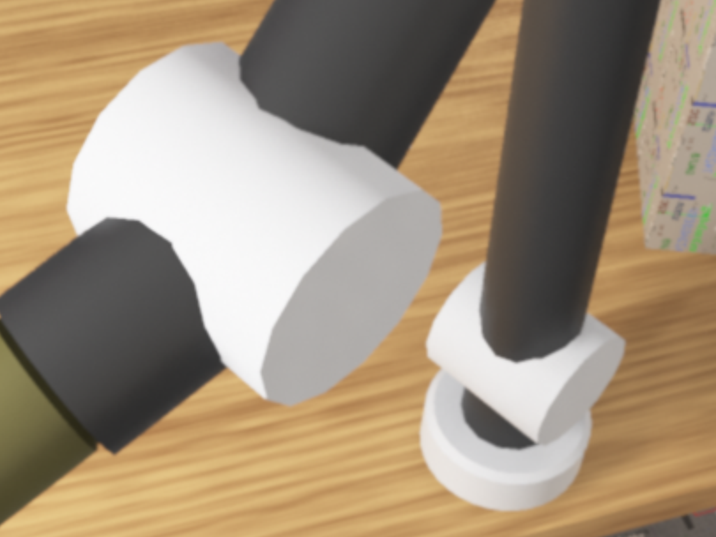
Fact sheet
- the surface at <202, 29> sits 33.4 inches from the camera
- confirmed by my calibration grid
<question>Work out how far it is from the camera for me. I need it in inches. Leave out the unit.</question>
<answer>33.4</answer>
